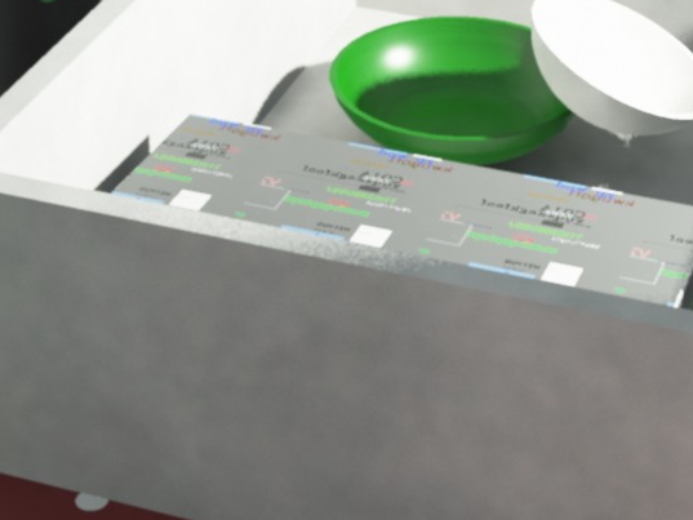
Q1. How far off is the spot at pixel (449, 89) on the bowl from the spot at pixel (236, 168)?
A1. approx. 20.7 cm

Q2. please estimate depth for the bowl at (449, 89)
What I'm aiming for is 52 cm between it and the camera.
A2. approx. 94.8 cm

